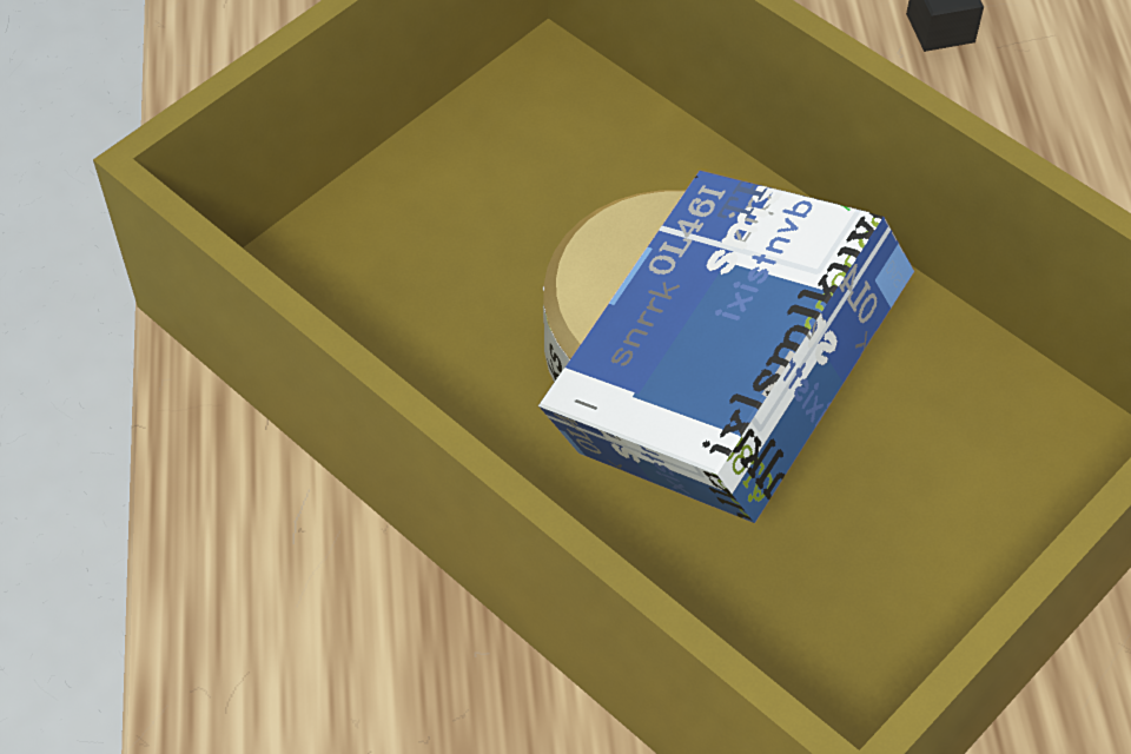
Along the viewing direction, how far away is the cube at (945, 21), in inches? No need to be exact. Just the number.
28
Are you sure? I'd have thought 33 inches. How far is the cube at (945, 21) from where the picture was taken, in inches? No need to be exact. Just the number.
28
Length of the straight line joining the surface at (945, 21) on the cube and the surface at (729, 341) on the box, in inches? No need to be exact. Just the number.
9
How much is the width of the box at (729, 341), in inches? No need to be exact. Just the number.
3
